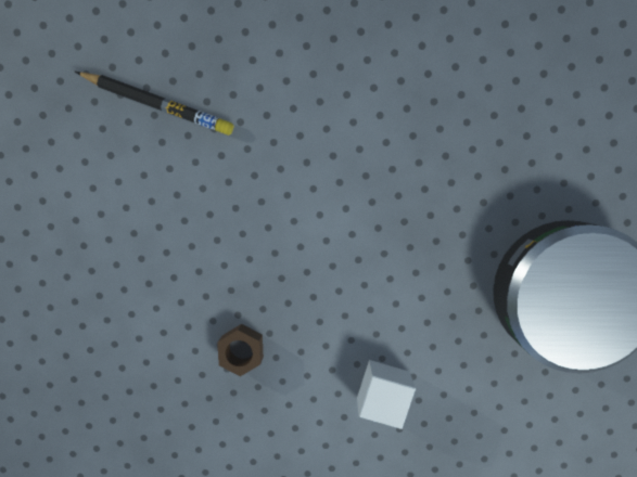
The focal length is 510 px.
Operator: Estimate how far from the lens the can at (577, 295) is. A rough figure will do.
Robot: 28 cm
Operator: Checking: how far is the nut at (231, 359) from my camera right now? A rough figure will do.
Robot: 32 cm
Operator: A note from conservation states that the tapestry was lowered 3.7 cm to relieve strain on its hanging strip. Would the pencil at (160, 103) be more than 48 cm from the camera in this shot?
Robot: no
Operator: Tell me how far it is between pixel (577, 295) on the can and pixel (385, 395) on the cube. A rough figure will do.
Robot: 12 cm
